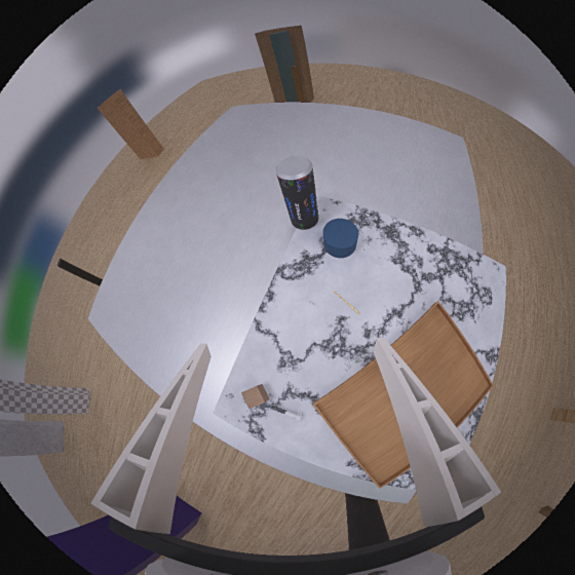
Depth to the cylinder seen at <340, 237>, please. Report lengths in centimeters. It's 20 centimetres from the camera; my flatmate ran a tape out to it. 20
